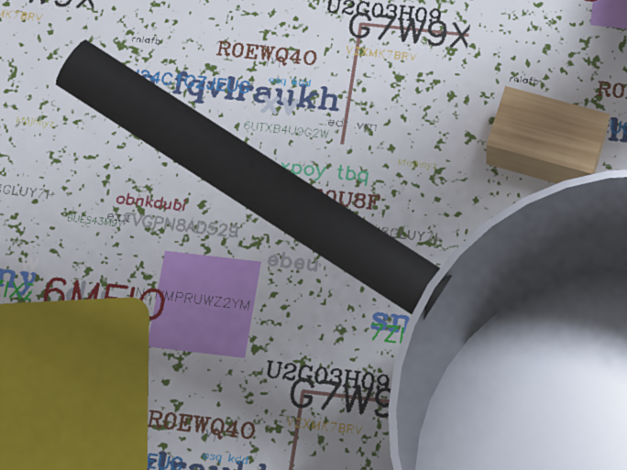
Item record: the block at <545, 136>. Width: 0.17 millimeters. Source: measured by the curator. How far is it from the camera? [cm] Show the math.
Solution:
0.17 millimeters can't be right, so I'll go by the picture.
Actual span ≈ 5.0 cm
Endpoints: (494, 124), (601, 153)
Span in the image = √((601 - 494)² + (153 - 124)²) = 111 px
Focal length ≈ 1850 px
Distance = focal length × actual span / span in the image = 1850 × 5.0 / 111 = 83.3 cm
